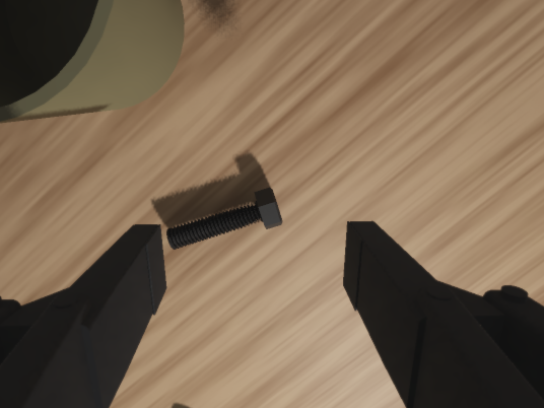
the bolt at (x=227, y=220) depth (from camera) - 184 mm
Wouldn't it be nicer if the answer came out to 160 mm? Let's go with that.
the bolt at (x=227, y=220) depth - 184 mm
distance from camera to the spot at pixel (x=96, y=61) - 84 mm
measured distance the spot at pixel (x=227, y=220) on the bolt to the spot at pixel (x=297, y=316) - 79 mm
